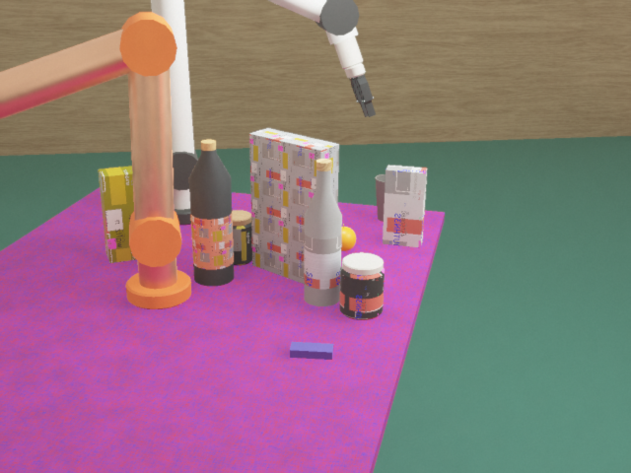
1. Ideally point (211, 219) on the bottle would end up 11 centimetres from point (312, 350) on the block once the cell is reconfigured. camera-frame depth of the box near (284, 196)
172 centimetres
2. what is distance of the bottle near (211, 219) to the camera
169 centimetres
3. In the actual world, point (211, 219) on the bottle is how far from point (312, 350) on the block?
39 centimetres
